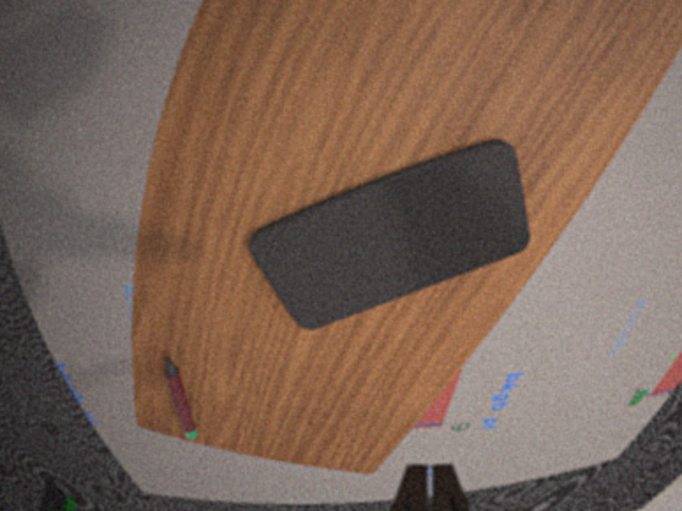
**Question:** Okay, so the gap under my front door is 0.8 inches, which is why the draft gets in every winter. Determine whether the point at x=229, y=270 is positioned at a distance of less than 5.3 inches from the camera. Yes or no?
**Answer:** No

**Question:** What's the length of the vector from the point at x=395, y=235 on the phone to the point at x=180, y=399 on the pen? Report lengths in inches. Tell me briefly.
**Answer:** roughly 7.6 inches

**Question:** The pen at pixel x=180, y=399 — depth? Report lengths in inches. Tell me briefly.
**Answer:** About 9.8 inches.

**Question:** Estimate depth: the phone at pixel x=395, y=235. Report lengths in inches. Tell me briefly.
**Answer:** Roughly 7.6 inches.

